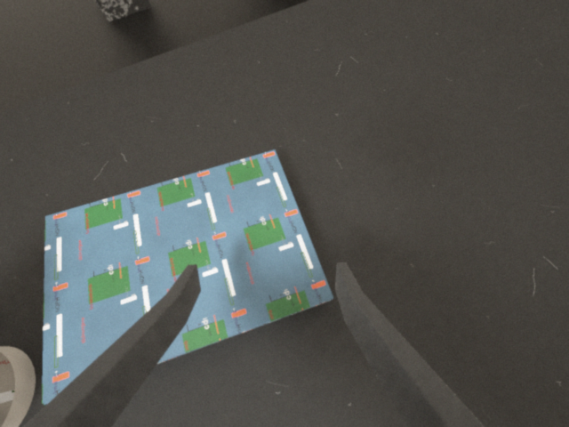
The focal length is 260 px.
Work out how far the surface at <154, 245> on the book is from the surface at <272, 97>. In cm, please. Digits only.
19.5
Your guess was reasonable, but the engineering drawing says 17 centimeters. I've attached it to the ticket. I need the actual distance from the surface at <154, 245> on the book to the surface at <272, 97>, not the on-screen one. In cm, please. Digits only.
17
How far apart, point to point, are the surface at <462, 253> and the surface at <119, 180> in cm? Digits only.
27.2
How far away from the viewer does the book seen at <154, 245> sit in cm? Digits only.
17
